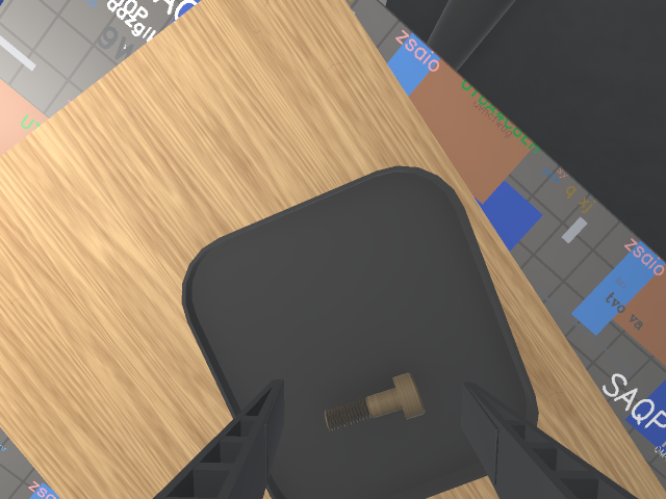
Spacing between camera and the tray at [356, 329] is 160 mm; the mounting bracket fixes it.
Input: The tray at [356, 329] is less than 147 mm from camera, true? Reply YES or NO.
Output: NO.
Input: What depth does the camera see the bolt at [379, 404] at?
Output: 150 mm.
